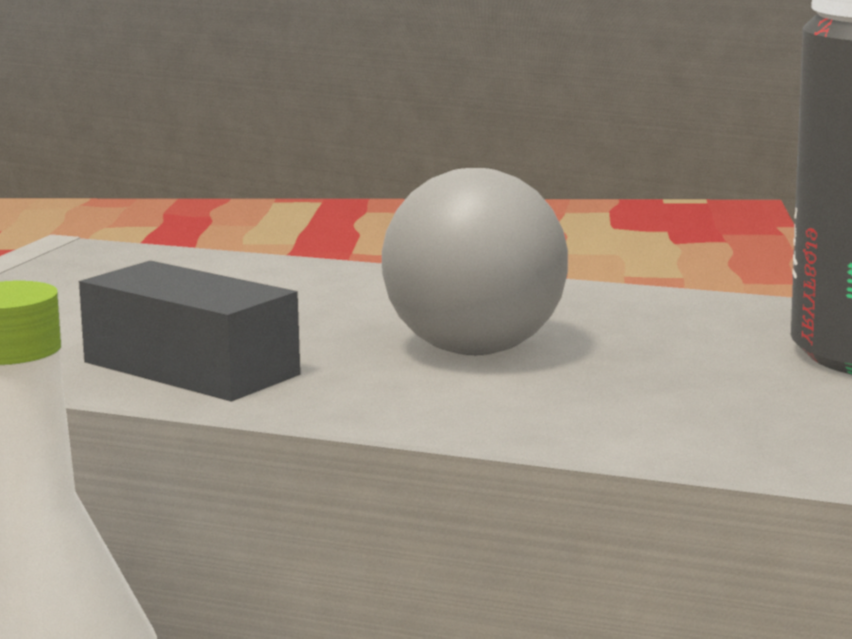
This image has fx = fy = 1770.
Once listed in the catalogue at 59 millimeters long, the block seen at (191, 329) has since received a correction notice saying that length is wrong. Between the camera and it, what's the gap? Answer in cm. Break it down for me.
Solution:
True size ~ 8.2 cm
Edges: (80, 308), (300, 353)
Size in pixels = sqrt((300 - 80)**2 + (353 - 308)**2) = 225 px
Distance = focal length * true size / size in pixels = 1770 * 8.2 / 225 = 64.5 cm
